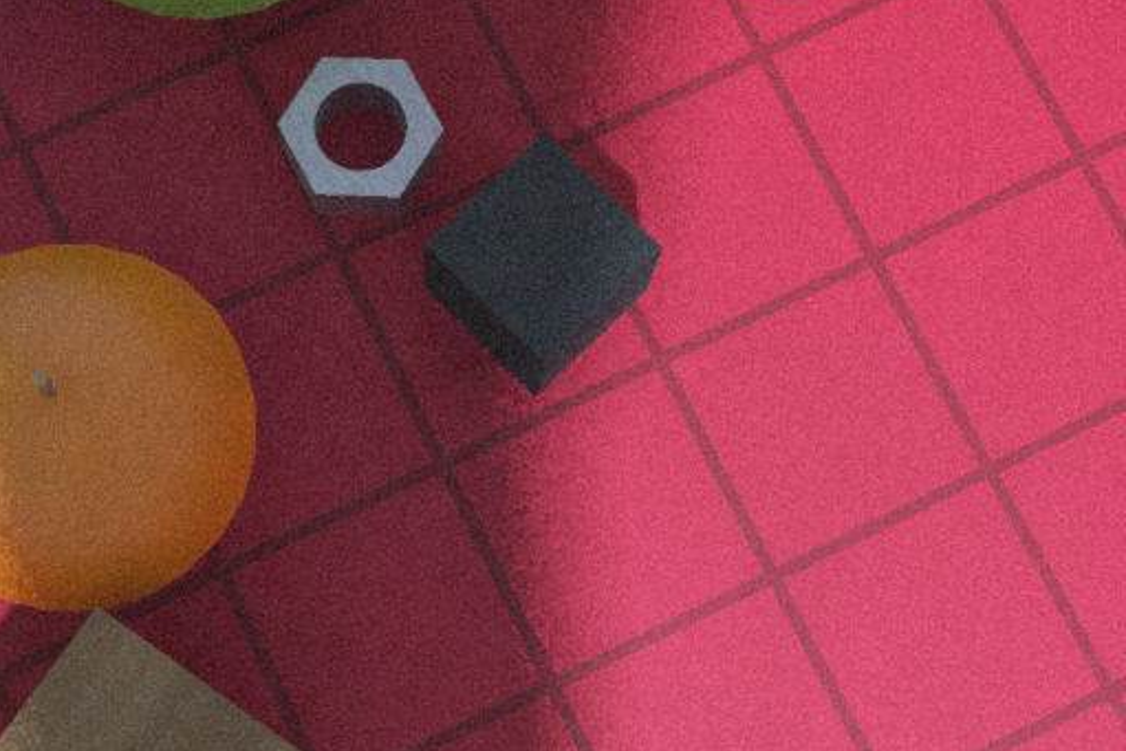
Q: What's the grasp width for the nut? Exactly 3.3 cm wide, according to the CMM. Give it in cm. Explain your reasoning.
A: Physical size = 3.3 cm, as given
Answer: 3.3 cm
